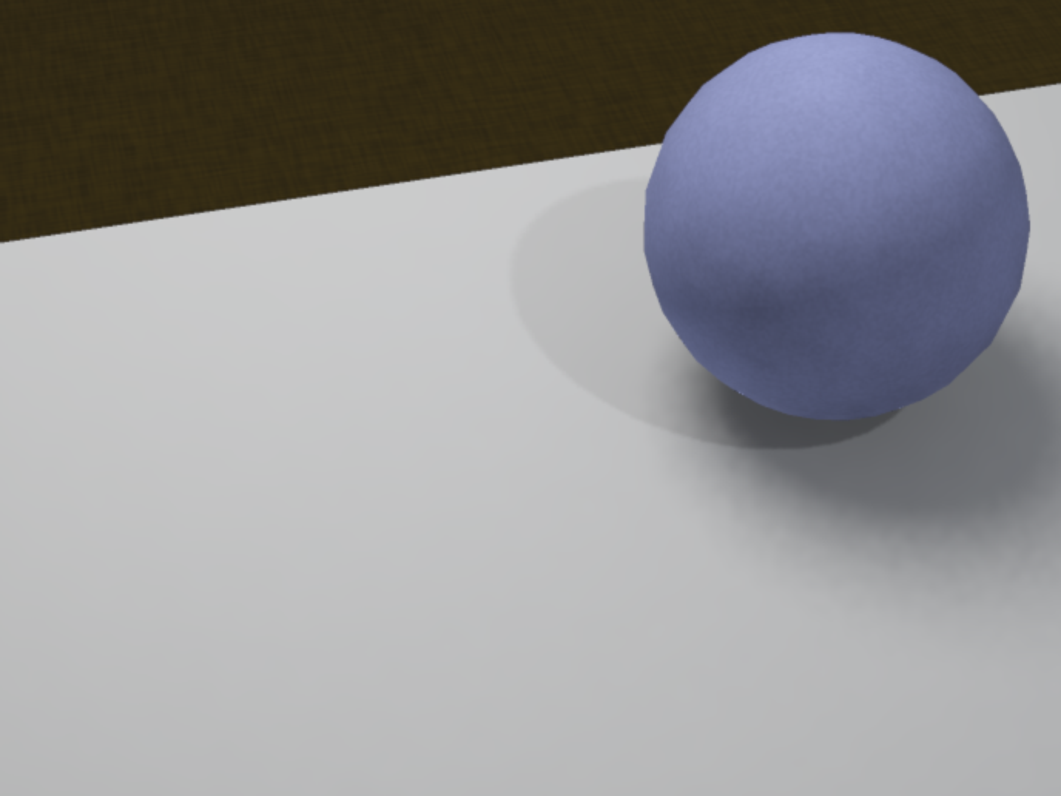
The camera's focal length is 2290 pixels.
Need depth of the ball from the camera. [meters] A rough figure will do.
Estimated at 0.31 m.
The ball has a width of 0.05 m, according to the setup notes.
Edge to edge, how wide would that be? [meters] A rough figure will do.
0.05 m
